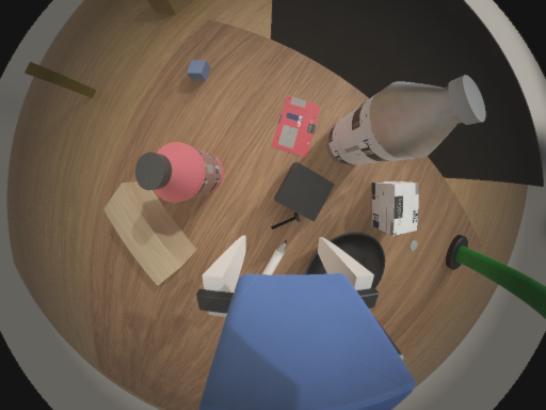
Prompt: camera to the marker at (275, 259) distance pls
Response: 269 millimeters.

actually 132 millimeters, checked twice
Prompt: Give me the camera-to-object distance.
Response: 132 millimeters.

